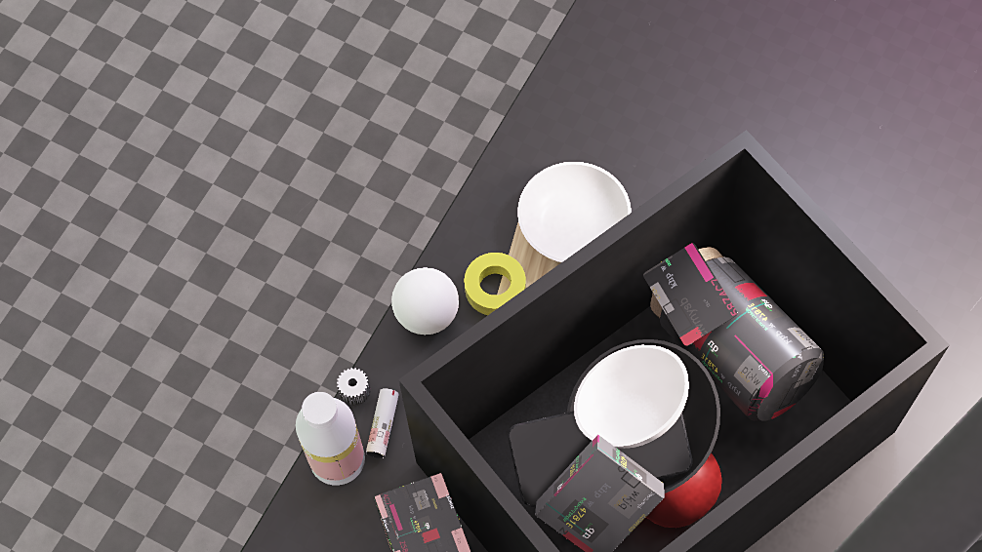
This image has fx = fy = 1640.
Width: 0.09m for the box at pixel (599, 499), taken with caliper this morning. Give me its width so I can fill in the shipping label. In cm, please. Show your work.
True size = 9.0 cm (as stated)
No estimate is needed, so the answer is 9.0 cm.
